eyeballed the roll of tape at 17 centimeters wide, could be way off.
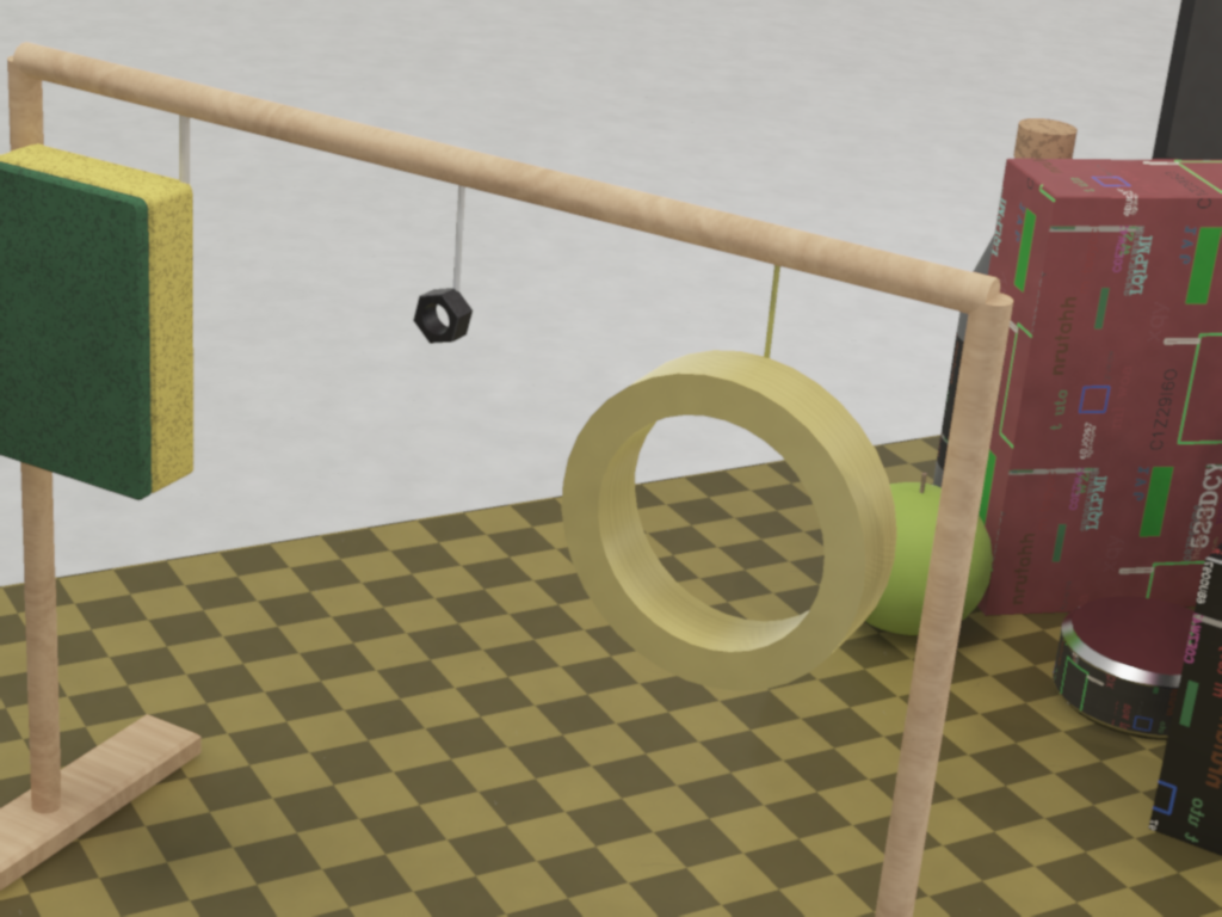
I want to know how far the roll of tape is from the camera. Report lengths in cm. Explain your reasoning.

Actual size ≈ 10.1 cm
Edges: (609, 398), (848, 637)
Size in the image = √((848 − 609)² + (637 − 398)²) = 338 px
Focal length ≈ 2230 px
Distance from the camera = focal length × actual size / size in the image = 2230 × 10.1 / 338 = 66.6 cm
